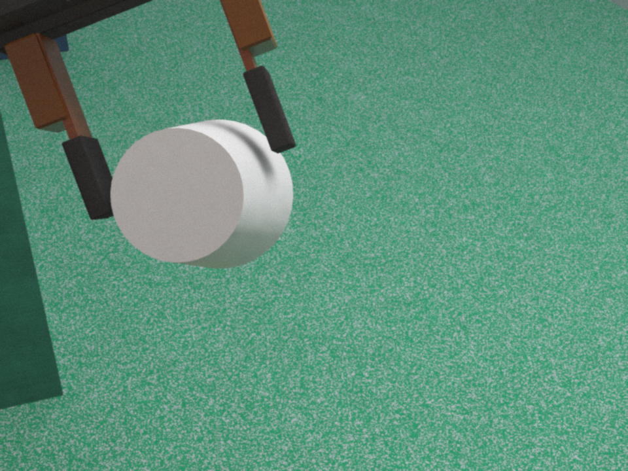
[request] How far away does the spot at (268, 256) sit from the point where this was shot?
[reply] 201.8 cm.
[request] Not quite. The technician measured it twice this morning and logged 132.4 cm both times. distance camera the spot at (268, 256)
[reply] 132.4 cm.
